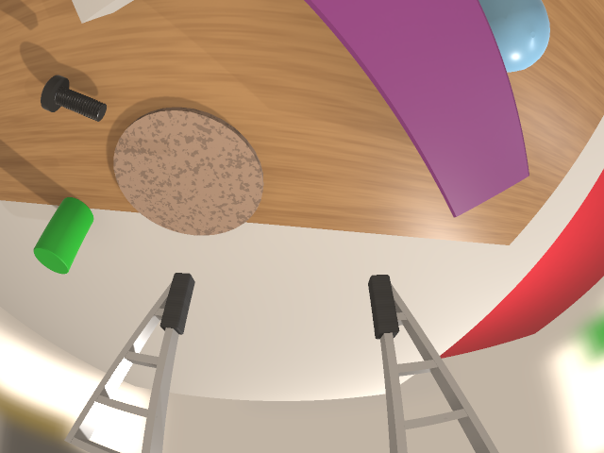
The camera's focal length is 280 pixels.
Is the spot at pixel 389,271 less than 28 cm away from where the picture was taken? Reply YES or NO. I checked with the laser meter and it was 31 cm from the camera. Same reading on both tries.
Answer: NO
